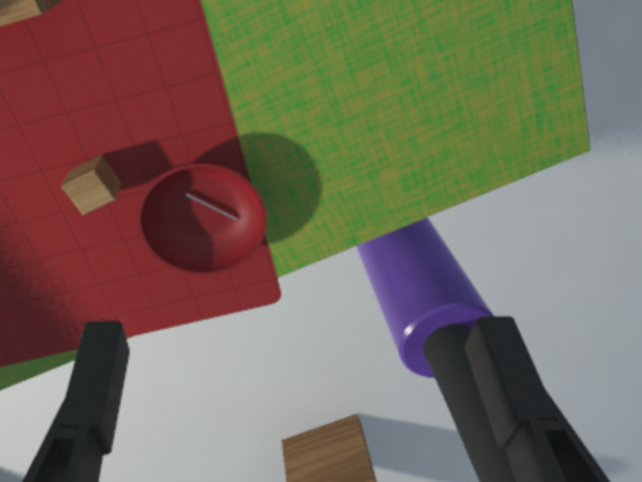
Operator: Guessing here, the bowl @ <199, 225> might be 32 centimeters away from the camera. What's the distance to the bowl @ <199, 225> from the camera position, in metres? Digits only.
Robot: 0.402
